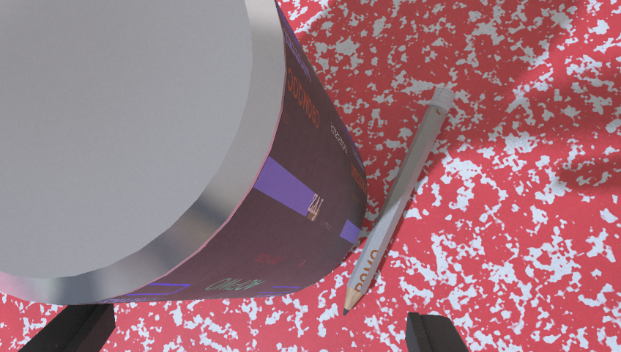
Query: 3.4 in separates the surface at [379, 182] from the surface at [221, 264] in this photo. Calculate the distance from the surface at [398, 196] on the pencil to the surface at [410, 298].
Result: It comes to 1.2 in.
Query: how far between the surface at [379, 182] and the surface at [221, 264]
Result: Straight line: 3.4 in.
